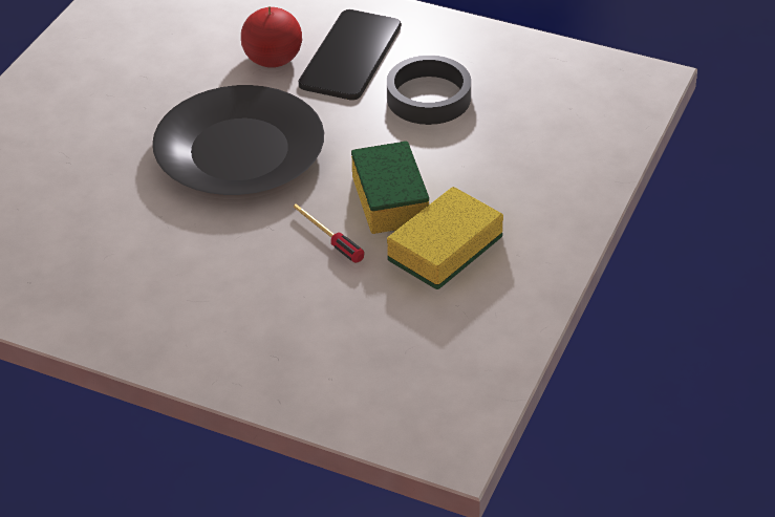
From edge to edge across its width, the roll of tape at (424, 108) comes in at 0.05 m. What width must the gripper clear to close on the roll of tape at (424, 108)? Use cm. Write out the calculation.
Real size = 5.0 cm, as given
So the width is 5.0 cm.
